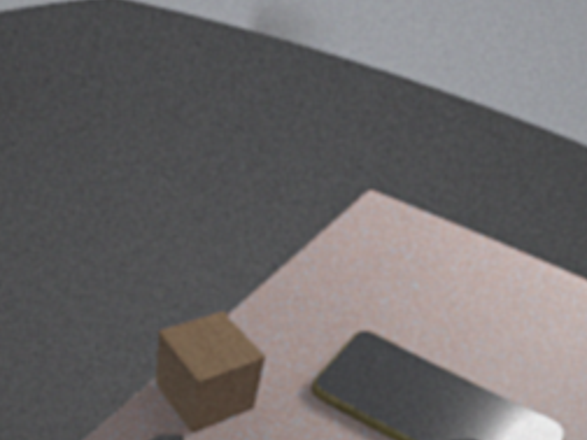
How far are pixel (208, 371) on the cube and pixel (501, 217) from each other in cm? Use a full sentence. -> A string stretched from pixel (208, 371) on the cube to pixel (501, 217) would measure 268.1 centimetres.
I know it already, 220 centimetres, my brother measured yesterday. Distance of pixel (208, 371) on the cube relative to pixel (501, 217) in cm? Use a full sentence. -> As the crow flies, pixel (208, 371) on the cube to pixel (501, 217) is 220 centimetres.
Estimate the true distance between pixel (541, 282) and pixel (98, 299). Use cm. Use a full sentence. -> The distance from pixel (541, 282) to pixel (98, 299) is 118.7 centimetres.
